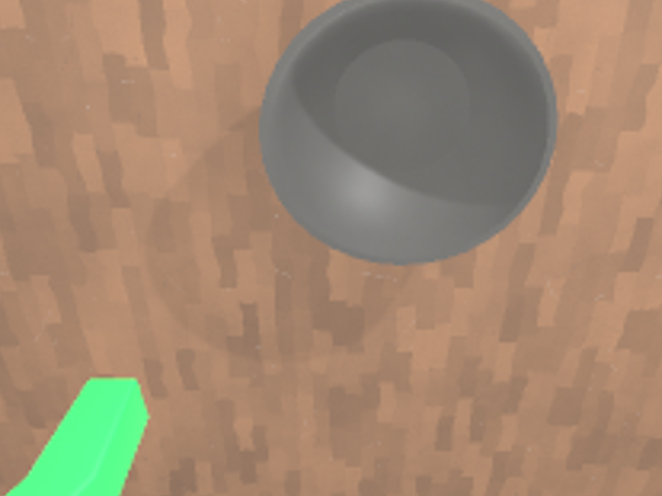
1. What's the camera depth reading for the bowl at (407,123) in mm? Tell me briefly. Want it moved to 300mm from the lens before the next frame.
Approximately 232mm.
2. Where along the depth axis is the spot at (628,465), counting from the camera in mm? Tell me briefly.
The spot at (628,465) sits about 344mm away.
